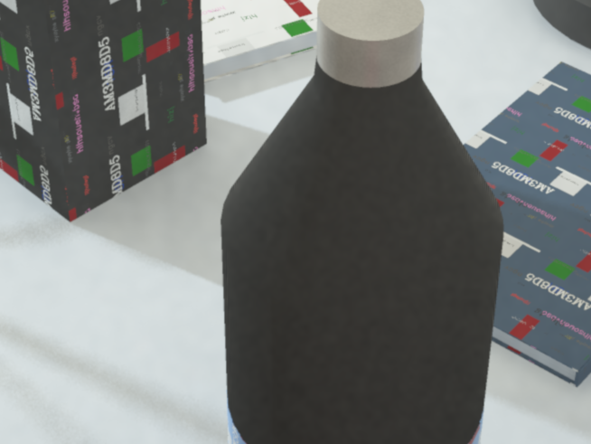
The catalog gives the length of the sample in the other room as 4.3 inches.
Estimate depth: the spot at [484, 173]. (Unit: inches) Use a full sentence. In camera coordinates, the spot at [484, 173] has a depth of 34.7 inches.
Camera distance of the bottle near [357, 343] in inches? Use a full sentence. The bottle near [357, 343] sits 19.4 inches from the camera.
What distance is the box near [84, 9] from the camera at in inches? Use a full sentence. The z-distance from the camera to the box near [84, 9] is 31.4 inches.
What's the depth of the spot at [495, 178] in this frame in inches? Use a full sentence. Relative to the camera, the spot at [495, 178] sits at a depth of 34.6 inches.
